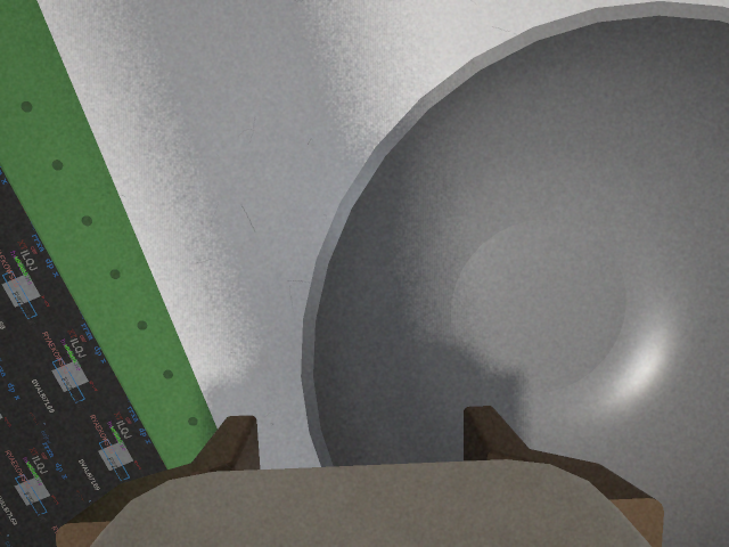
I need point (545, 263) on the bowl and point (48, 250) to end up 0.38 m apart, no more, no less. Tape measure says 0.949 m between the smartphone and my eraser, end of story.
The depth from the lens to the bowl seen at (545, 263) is 0.163 m.
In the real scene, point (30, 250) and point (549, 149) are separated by 1 m, point to point.
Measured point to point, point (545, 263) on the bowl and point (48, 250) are 0.18 m apart.
